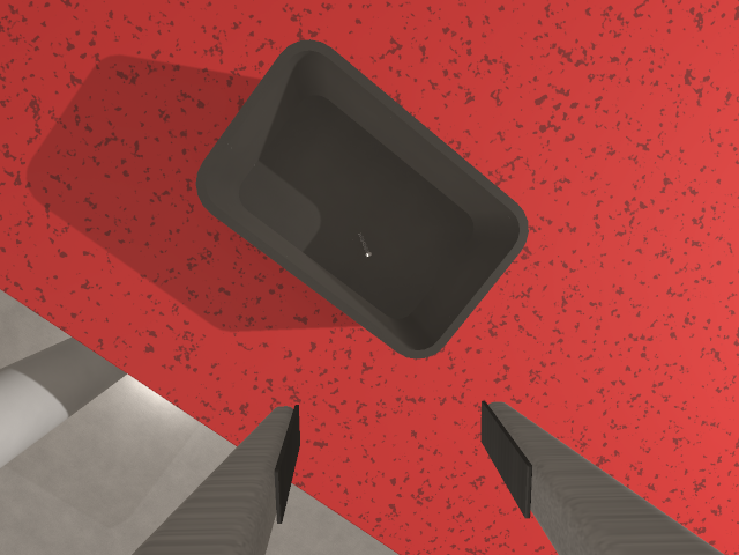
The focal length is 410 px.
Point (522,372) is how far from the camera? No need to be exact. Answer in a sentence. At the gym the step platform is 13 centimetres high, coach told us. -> I'd say 34 centimetres.
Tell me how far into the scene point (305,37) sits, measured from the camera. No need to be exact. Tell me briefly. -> Looks like 29 centimetres.
